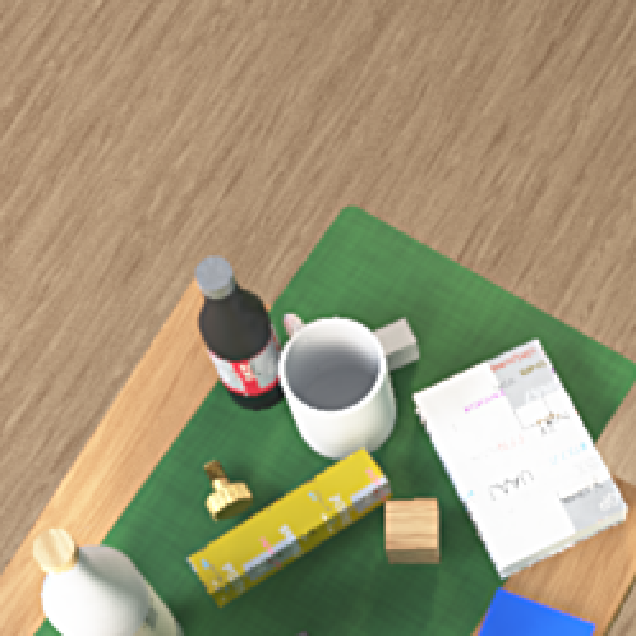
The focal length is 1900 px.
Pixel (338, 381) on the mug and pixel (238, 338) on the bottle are 16 cm apart.
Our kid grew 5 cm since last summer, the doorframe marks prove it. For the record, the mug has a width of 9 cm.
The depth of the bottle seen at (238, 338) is 158 cm.
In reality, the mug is 9 cm wide.
